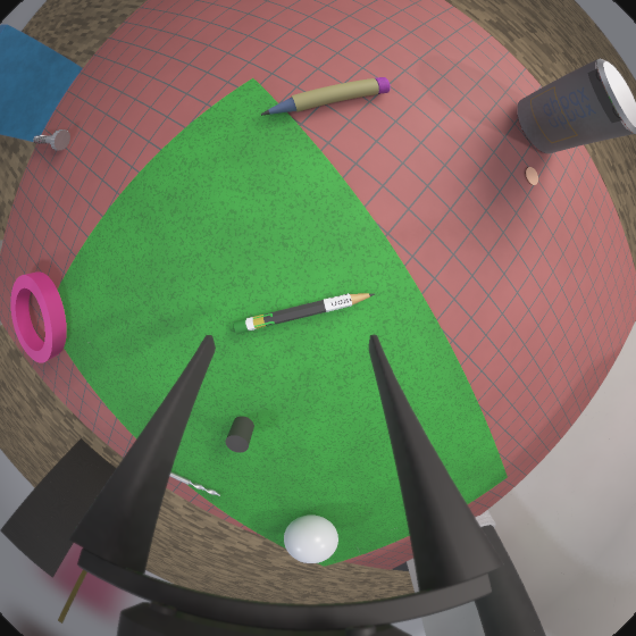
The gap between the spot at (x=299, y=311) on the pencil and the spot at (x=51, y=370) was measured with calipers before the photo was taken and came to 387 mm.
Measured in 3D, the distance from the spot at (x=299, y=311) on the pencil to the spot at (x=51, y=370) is 387 mm.
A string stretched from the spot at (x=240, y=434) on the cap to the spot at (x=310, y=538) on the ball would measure 177 mm.
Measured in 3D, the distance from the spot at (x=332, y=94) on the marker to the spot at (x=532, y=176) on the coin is 229 mm.
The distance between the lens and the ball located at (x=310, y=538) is 258 mm.
